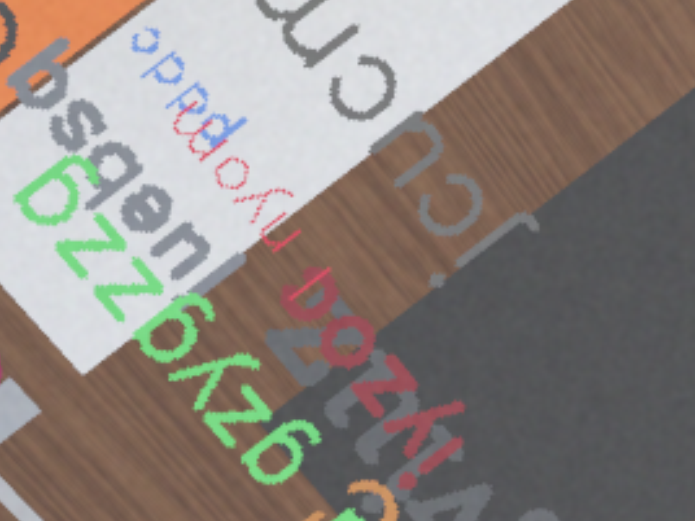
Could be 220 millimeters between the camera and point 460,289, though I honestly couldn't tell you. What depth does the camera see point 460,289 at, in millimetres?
Approx. 283 millimeters
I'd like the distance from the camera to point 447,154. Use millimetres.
Approx. 272 millimeters
